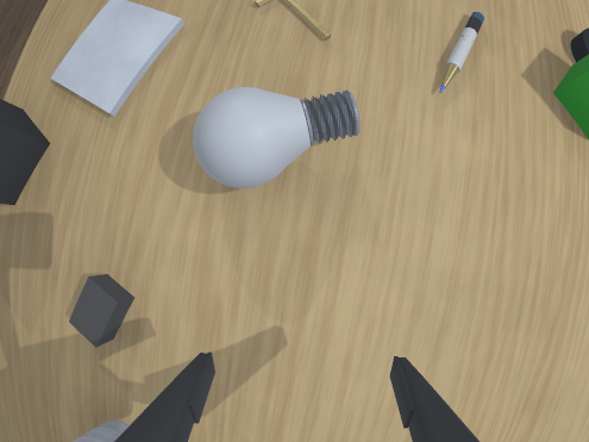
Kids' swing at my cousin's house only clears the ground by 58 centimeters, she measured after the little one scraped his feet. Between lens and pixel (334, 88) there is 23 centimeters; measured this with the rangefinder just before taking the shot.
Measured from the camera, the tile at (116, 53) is 23.3 centimeters away.
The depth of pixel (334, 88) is 23 centimeters.
